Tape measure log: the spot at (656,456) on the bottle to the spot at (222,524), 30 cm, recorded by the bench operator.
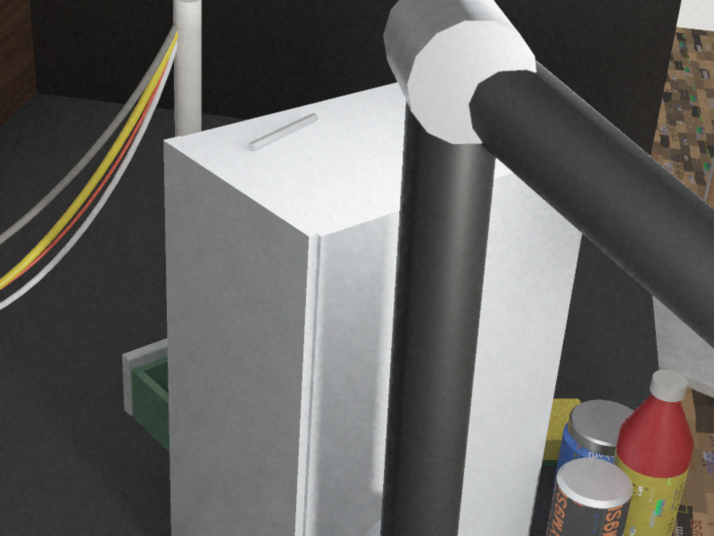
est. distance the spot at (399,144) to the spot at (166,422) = 28 cm.
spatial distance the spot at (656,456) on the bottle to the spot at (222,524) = 30 cm.
